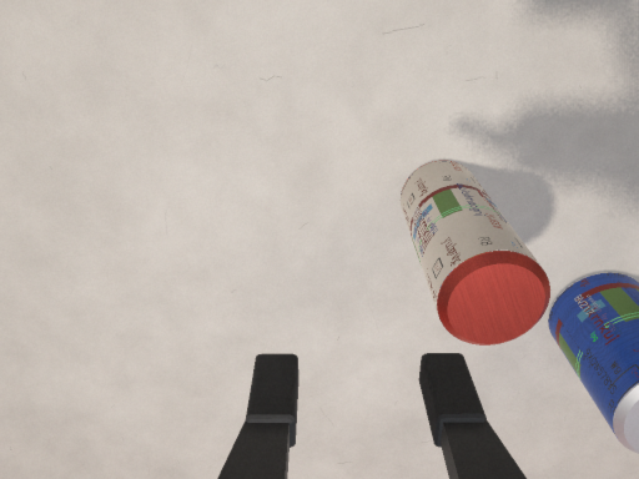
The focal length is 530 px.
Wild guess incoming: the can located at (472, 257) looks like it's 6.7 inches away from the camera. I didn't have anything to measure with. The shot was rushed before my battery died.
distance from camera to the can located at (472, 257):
9.4 inches
